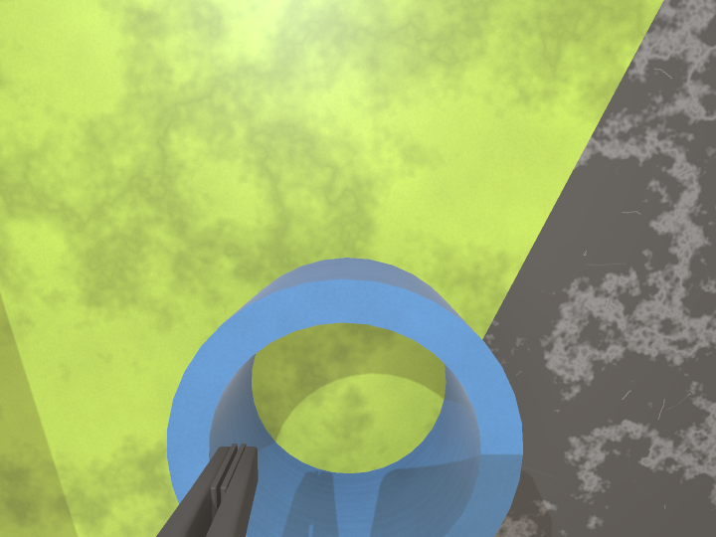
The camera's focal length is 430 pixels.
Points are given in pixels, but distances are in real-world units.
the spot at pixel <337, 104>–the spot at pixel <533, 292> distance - 10 centimetres
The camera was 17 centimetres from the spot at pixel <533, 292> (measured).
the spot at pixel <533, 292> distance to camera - 17 centimetres
